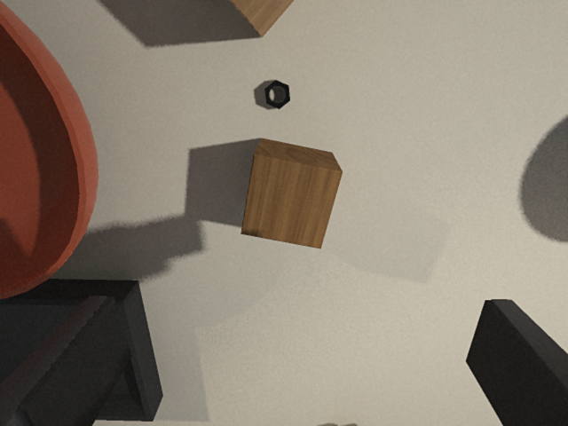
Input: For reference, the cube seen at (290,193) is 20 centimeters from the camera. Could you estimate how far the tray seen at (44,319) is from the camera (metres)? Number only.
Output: 0.315
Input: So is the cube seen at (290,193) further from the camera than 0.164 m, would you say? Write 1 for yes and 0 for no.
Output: 1
